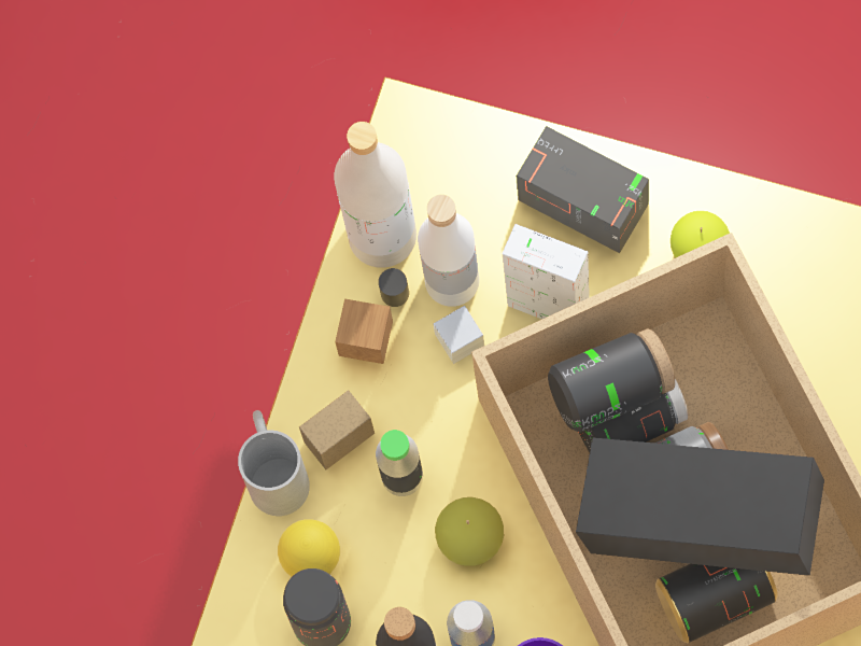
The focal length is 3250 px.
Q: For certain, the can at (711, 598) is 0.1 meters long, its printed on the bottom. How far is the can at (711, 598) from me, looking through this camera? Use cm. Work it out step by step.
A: True span ≈ 10.0 cm (from the question)
Edge pixels: (667, 613), (758, 570)
Span in the image = √((758 − 667)² + (613 − 570)²) = 101 px
Depth = focal length × true span / span in the image = 3250 × 10.0 / 101 = 321.8 cm
